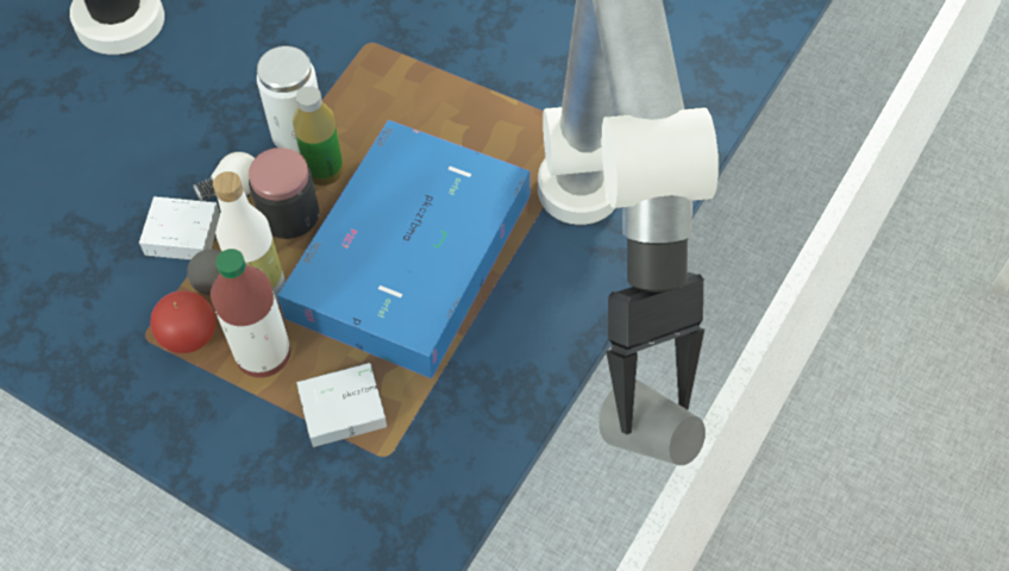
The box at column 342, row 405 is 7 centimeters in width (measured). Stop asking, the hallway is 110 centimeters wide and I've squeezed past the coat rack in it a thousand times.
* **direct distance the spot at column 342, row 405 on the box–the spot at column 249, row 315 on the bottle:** 13 centimeters
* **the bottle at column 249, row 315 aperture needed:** 5 centimeters
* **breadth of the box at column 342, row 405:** 7 centimeters
